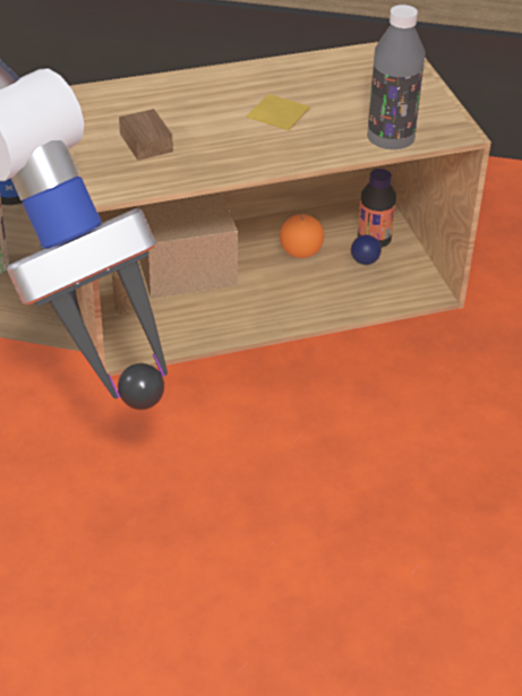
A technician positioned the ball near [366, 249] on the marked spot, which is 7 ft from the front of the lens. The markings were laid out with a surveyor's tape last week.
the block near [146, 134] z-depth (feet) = 6
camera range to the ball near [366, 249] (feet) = 7
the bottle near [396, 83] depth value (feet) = 6
